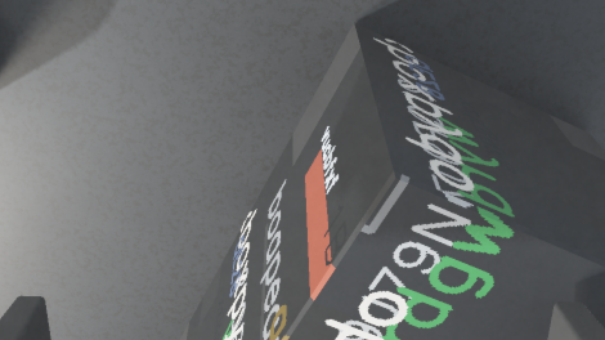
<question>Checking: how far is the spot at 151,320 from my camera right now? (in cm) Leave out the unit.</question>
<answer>24.9</answer>
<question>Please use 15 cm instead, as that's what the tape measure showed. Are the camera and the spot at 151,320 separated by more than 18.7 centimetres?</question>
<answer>no</answer>
